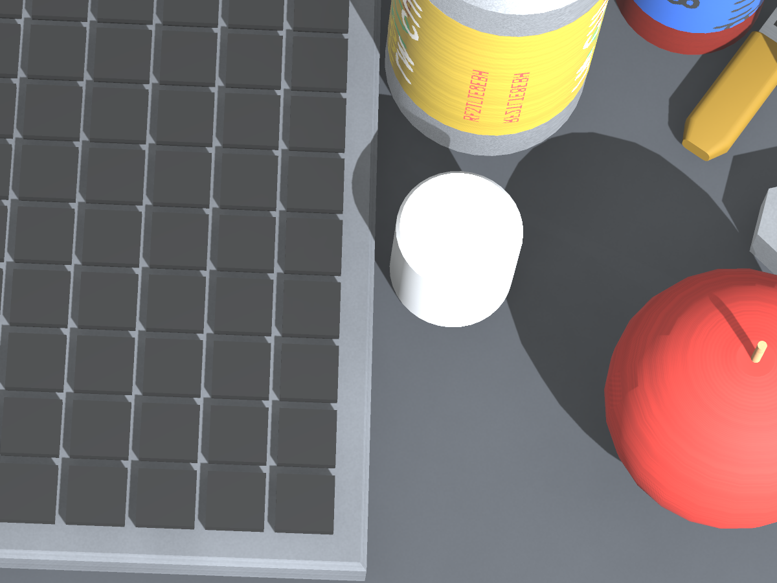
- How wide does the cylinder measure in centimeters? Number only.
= 3.5
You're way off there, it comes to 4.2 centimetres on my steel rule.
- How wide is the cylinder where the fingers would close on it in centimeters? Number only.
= 4.2
